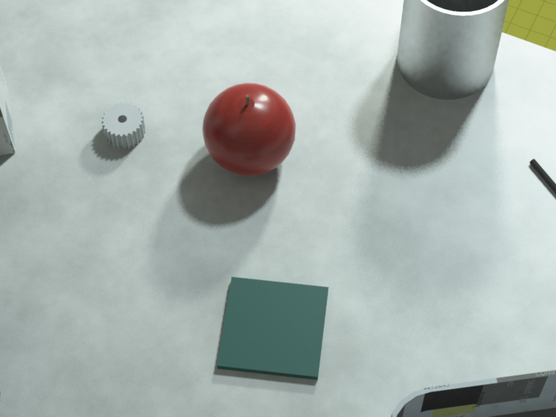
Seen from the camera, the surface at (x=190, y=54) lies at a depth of 1.062 meters.
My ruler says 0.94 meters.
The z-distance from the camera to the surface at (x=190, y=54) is 0.94 meters.
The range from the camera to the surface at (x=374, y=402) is 0.789 meters.
